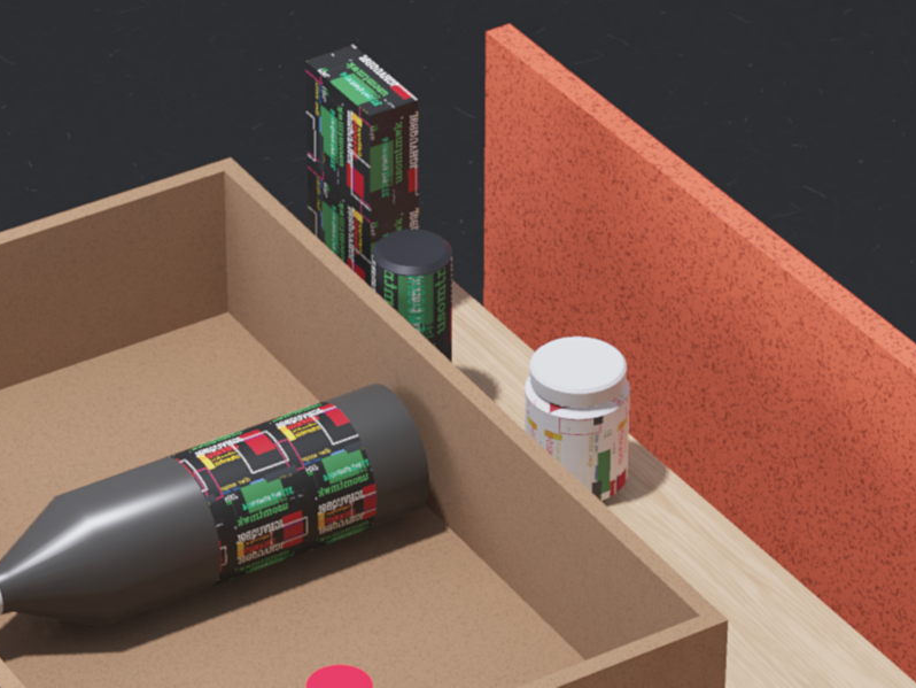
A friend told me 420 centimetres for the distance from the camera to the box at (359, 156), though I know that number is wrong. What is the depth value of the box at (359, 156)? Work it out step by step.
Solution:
Real size ≈ 15.7 cm
Edge pixels: (361, 52), (364, 280)
Size in the image = sqrt((364 - 361)^2 + (280 - 52)^2) = 228 px
Focal length ≈ 4880 px
Distance = focal length * real size / size in the image = 4880 * 15.7 / 228 = 336.0 cm
